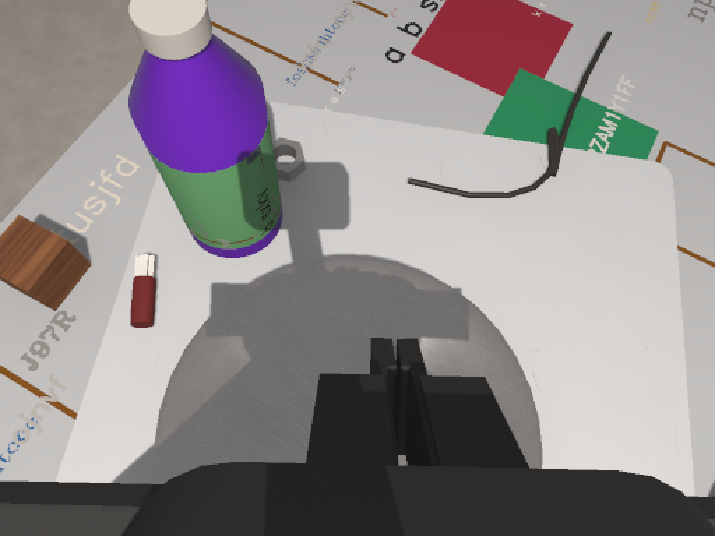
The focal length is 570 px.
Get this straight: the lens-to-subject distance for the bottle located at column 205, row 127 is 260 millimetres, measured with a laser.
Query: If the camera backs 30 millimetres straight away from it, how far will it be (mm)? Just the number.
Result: 290
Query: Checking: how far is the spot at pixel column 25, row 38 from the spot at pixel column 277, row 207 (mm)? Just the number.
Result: 1621
